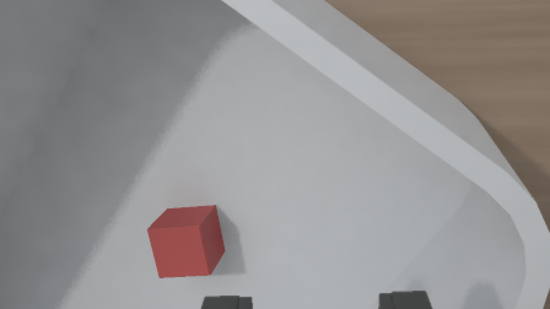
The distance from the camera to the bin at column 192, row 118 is 8.5 inches.
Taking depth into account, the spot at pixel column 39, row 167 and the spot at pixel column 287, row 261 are 4.4 inches apart.
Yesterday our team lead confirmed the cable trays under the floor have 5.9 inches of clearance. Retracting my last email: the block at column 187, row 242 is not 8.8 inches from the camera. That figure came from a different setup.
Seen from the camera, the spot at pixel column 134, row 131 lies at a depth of 8.8 inches.
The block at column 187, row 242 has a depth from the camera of 8.2 inches.
